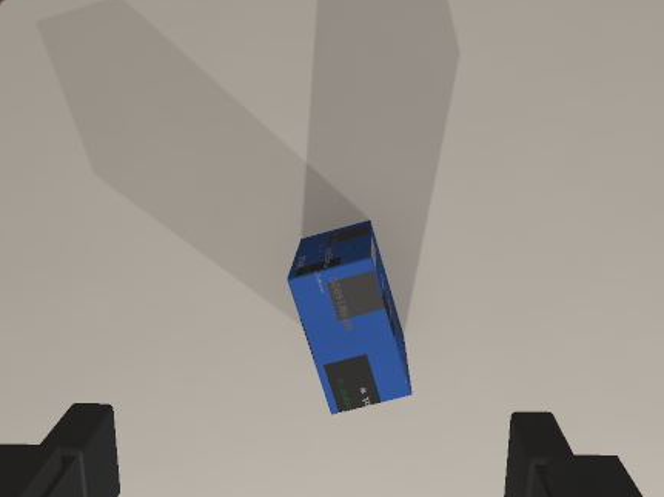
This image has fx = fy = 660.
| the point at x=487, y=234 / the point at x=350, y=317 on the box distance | 114 millimetres. |
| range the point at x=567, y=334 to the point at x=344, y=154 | 181 millimetres. |
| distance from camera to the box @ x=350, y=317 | 335 millimetres. |
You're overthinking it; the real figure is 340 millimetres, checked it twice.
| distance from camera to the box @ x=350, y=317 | 340 millimetres. |
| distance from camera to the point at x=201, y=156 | 398 millimetres. |
